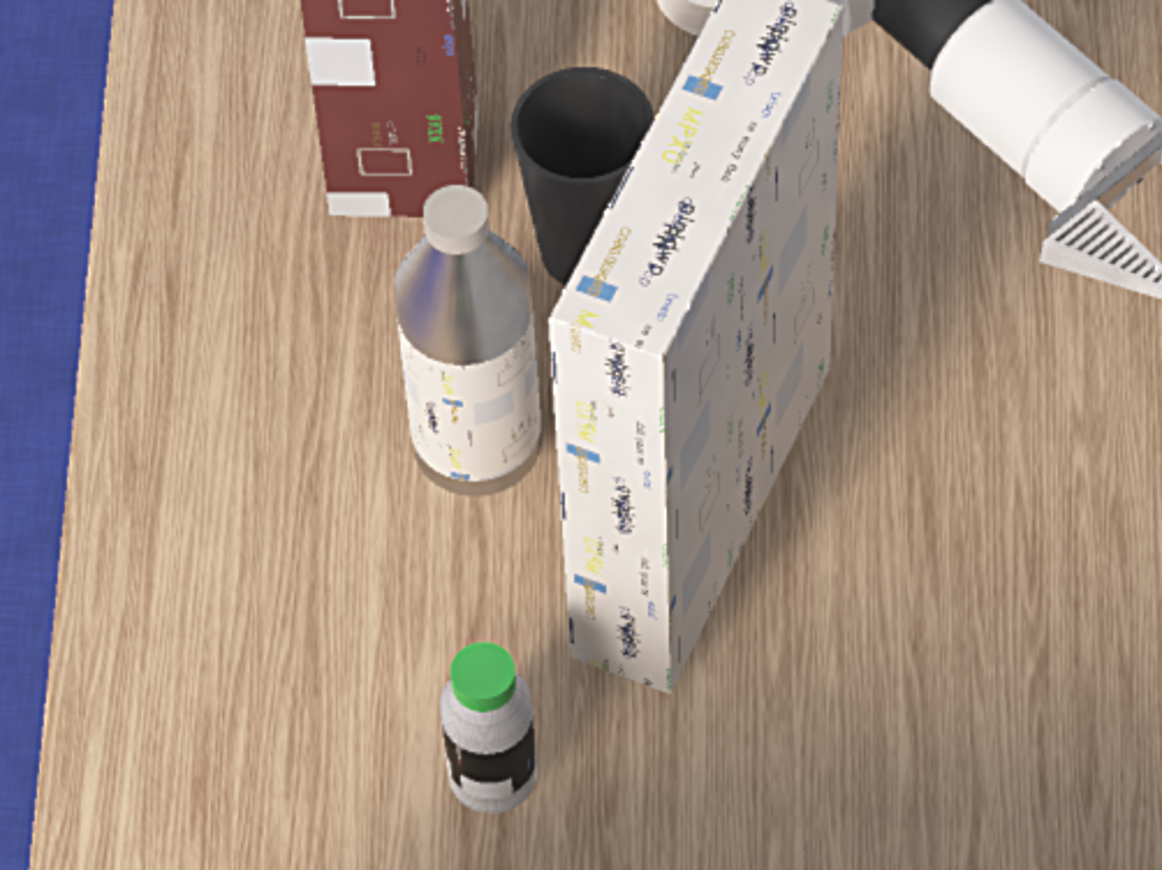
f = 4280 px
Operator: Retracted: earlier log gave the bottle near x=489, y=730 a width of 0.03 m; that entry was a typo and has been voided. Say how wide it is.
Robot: 0.04 m
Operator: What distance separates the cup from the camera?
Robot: 2.19 m
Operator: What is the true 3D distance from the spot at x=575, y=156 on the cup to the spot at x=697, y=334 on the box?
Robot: 0.34 m
